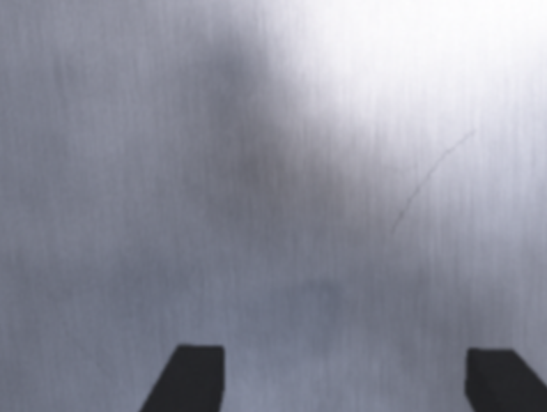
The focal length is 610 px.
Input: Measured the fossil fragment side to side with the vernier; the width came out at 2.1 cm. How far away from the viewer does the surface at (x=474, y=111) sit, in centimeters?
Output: 16.5
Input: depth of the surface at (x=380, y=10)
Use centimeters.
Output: 15.8
